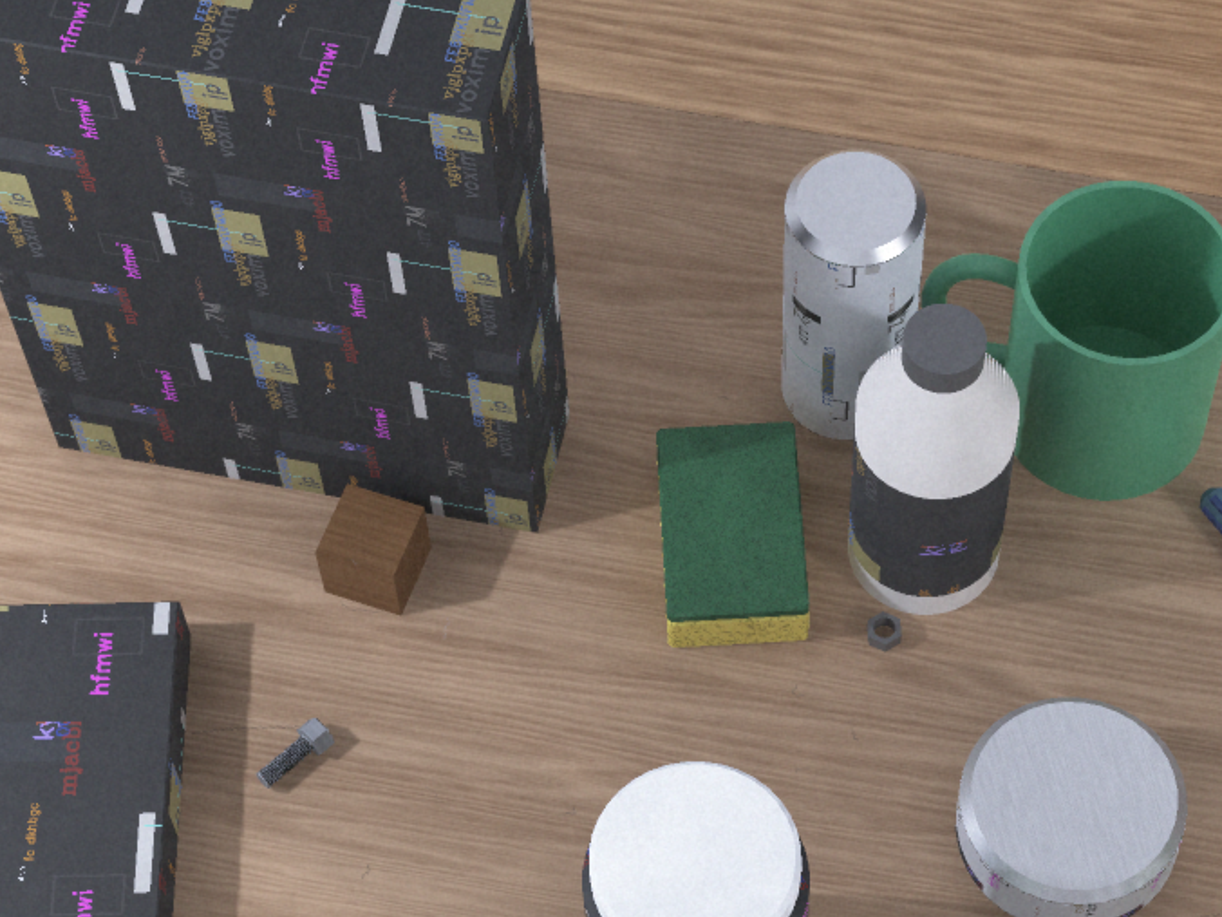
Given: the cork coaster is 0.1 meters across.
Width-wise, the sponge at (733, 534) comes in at 0.054 meters.
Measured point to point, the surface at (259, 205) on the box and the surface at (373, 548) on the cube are 0.177 meters apart.
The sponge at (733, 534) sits 1.245 meters from the camera.
